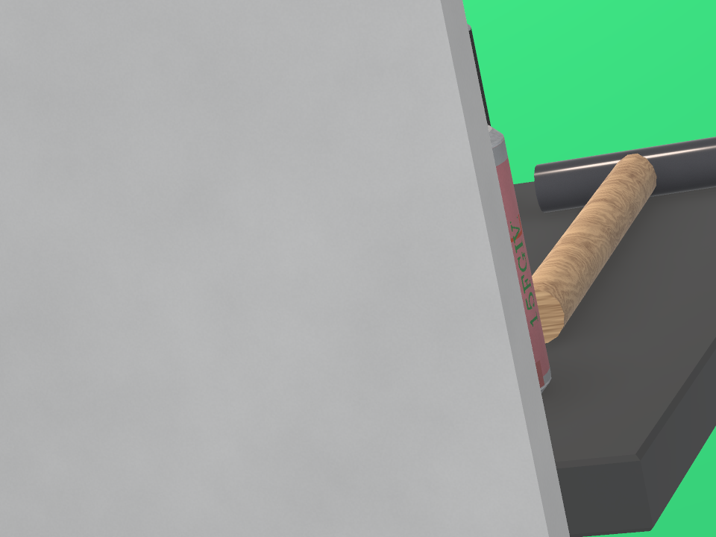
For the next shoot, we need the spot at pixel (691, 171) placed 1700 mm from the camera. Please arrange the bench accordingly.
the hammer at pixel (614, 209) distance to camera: 1231 mm.
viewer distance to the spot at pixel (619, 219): 1227 mm.
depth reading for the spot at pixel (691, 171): 1330 mm.
